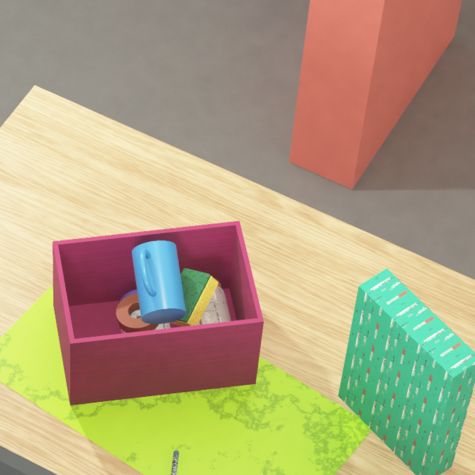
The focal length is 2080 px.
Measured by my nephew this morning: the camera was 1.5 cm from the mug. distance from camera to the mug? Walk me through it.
1.5 cm can't be right, so I'll go by the picture.
Physical span ≈ 6.8 cm
Edge pixels: (137, 285), (180, 279)
Span in pixels = √((180 − 137)² + (285 − 279)²) = 43 px
Distance from the camera = focal length × physical span ÷ span in pixels = 2080 × 6.8 ÷ 43 = 328.9 cm
